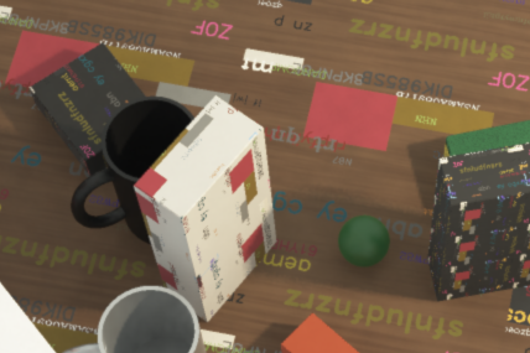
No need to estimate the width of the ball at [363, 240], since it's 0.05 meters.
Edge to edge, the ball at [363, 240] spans 0.05 meters.
